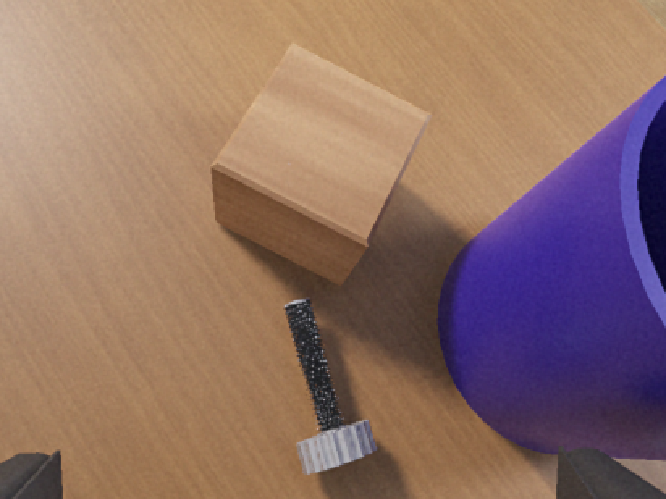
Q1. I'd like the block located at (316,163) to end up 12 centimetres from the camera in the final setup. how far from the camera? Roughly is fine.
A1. 14 centimetres

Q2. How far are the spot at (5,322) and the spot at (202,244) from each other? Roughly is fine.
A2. 5 centimetres

